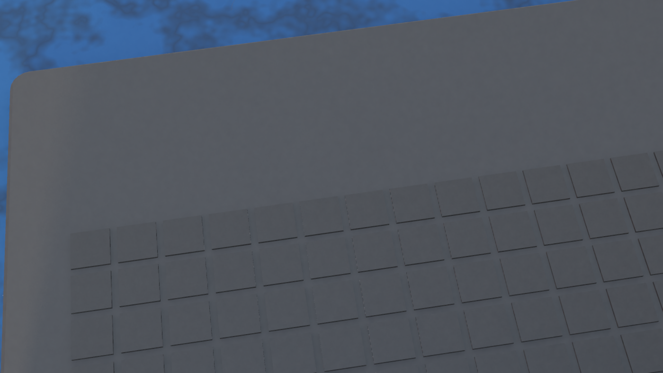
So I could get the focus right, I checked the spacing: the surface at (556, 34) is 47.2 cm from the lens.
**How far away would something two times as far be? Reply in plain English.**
Going by the figure you gave, it's 94.4 cm.

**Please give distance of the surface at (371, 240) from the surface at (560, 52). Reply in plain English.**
As the crow flies, the surface at (371, 240) to the surface at (560, 52) is 15 cm.

